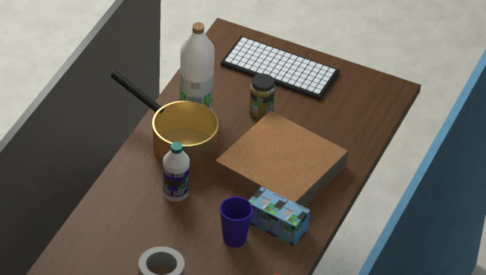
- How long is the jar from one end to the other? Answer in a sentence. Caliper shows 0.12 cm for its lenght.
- That 0.12 cm doesn't fit this picture. I'd estimate 0.12 metres.
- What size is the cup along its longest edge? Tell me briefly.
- Probably 0.12 metres.
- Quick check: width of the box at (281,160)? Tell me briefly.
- Around 0.26 metres, I'd say.
